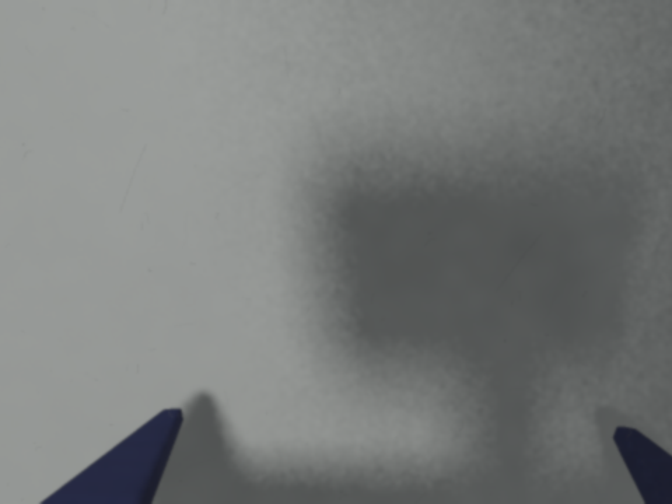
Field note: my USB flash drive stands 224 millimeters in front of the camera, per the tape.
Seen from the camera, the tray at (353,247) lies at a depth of 100 millimeters.
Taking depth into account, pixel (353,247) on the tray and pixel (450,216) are 18 millimeters apart.
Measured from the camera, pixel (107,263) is 102 millimeters away.
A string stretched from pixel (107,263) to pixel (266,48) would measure 50 millimeters.
